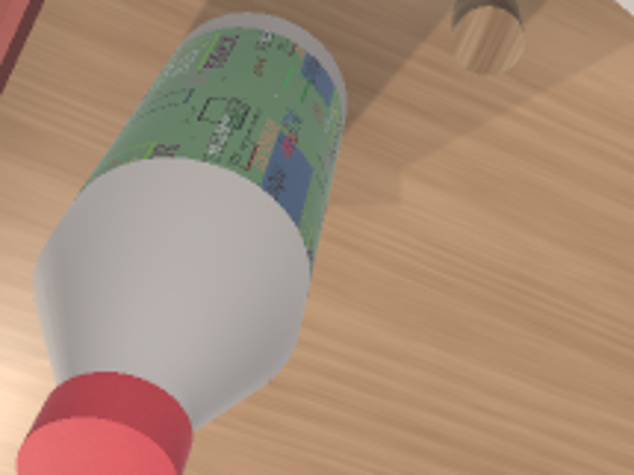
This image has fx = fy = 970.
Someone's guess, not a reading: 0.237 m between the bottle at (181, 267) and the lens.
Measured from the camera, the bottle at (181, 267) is 0.215 m away.
